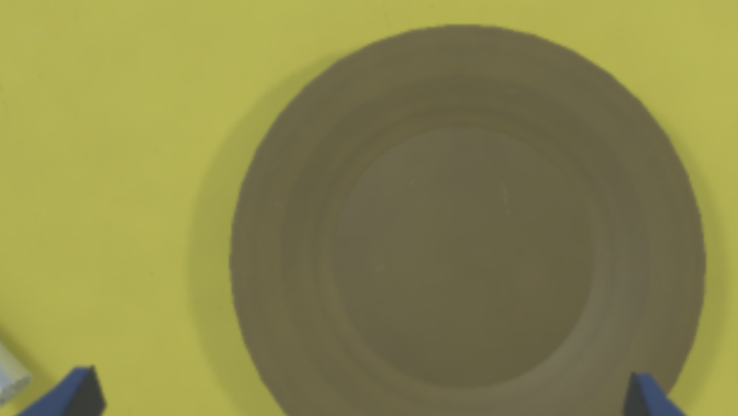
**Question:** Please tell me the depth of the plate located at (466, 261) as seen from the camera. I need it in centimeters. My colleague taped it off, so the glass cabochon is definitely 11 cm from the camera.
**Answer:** 32 cm

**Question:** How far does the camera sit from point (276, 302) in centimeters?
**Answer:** 33 cm

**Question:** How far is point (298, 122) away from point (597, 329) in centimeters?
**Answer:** 16.8 cm

